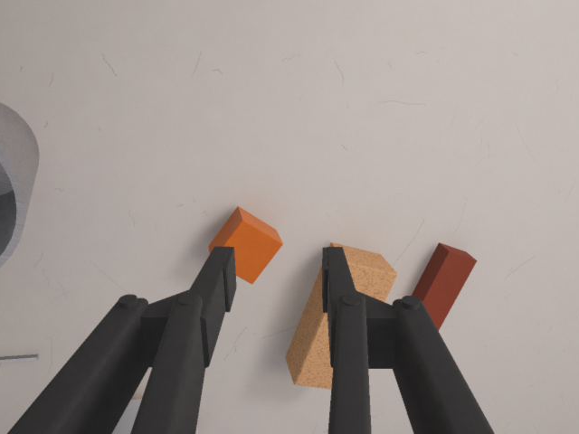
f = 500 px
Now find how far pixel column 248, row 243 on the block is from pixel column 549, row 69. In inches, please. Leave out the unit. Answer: 8.6
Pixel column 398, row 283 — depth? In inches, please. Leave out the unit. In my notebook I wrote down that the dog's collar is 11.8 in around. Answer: 13.5
